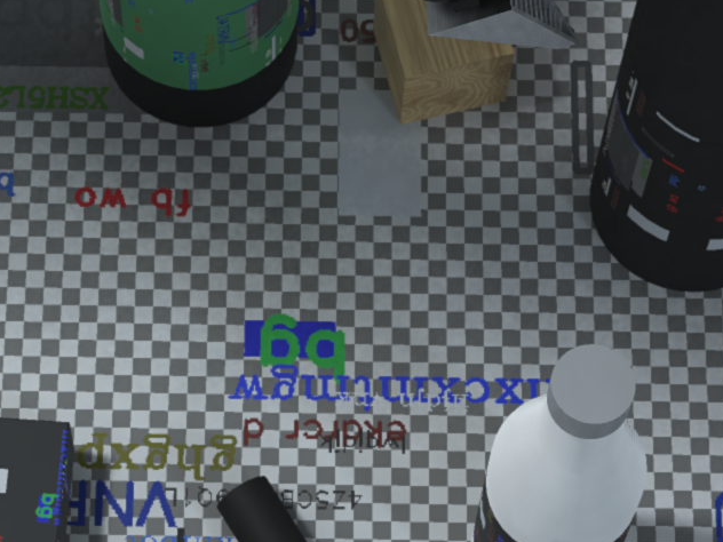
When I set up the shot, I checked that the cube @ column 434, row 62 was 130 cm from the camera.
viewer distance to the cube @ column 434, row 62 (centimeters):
130
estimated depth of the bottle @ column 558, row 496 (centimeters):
111.4
